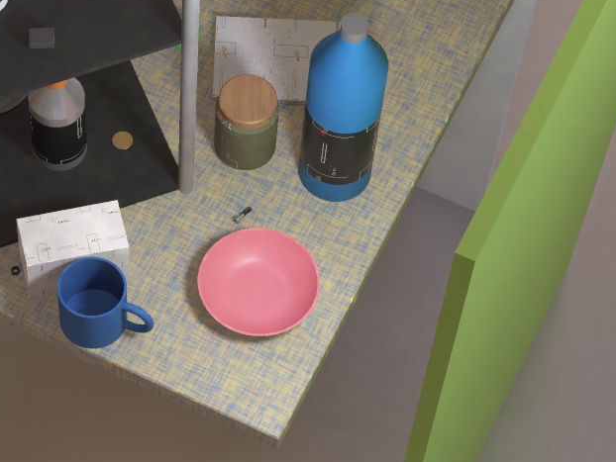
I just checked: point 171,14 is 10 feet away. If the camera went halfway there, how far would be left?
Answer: 5 feet
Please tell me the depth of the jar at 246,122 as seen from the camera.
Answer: 10.8 feet
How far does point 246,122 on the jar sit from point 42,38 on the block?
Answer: 1.3 feet
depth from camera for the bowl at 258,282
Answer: 10.8 feet
